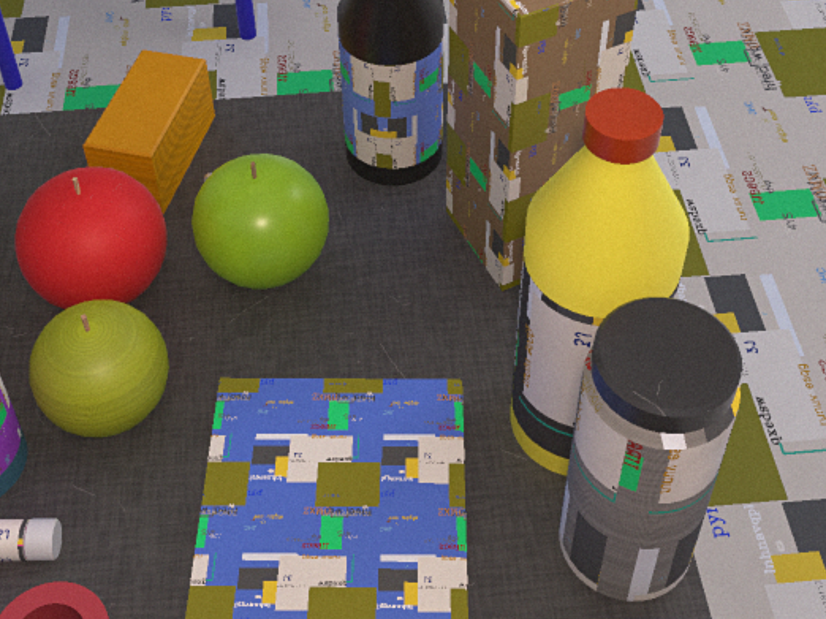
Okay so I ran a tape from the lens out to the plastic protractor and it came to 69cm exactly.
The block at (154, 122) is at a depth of 71.1cm.
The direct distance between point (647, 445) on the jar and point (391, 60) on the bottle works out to 28cm.
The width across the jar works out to 5.7cm.
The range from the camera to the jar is 46.1cm.
